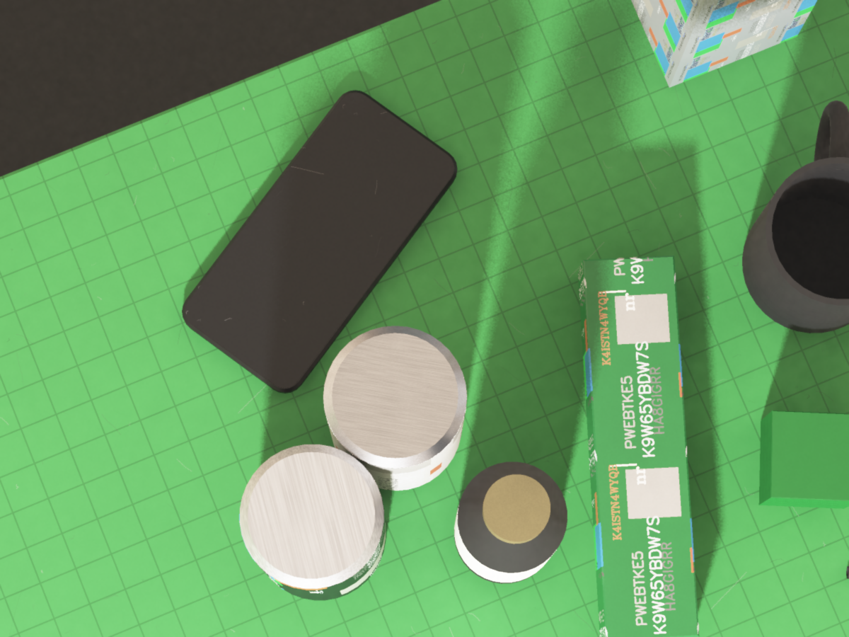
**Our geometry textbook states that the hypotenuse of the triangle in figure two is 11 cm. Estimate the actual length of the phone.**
15 cm

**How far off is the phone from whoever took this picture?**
131.1 cm

